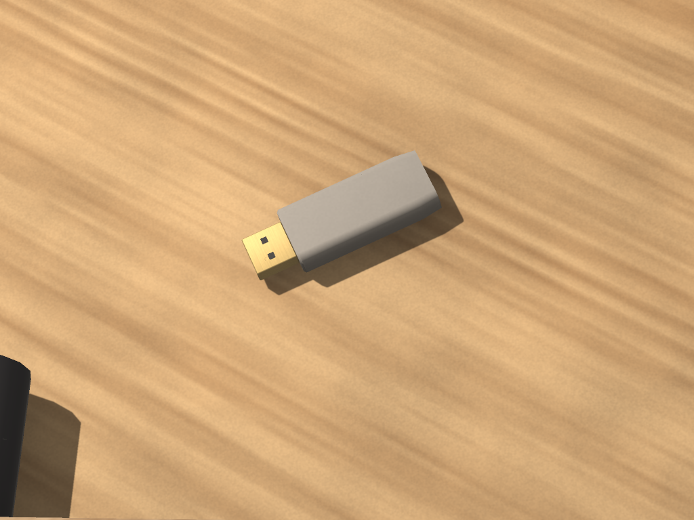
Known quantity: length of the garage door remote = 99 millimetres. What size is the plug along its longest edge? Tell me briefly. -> Around 54 millimetres long.
